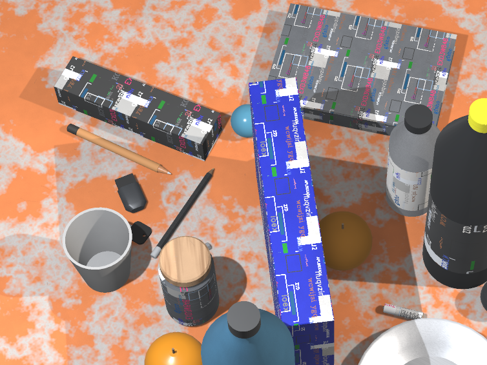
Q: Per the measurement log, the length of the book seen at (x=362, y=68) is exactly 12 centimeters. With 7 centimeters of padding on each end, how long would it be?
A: 26 centimeters
